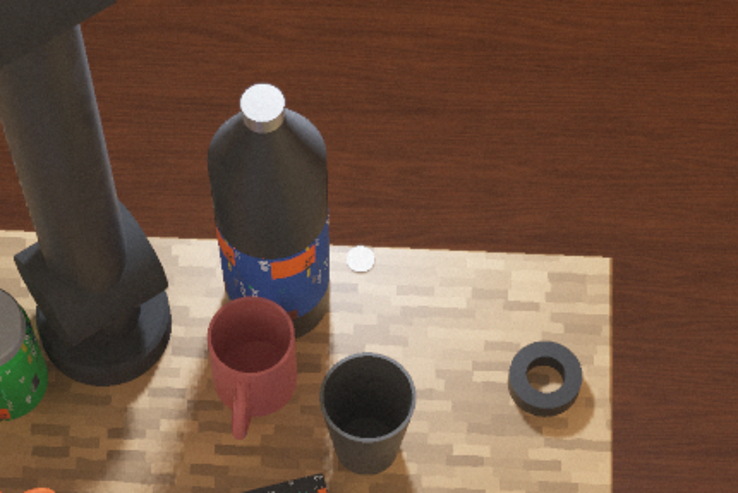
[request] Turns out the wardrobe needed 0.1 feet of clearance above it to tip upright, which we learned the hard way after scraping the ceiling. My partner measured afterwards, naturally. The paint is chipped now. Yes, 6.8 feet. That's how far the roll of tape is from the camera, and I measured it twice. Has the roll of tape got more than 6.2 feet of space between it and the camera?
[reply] Yes.
